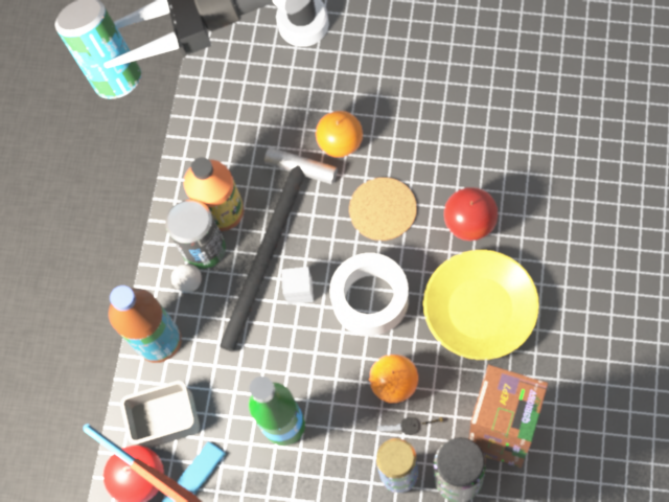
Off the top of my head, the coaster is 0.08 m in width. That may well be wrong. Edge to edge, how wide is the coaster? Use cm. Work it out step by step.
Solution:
Distance from the camera ~ 177.9 cm
Edges: (349, 209), (415, 209)
Apparent size = 415 - 349 = 66 px
Focal length ~ 1160 px
Actual size = distance from the camera * apparent size / focal length = 177.9 * 66 / 1160 = 10.1 cm
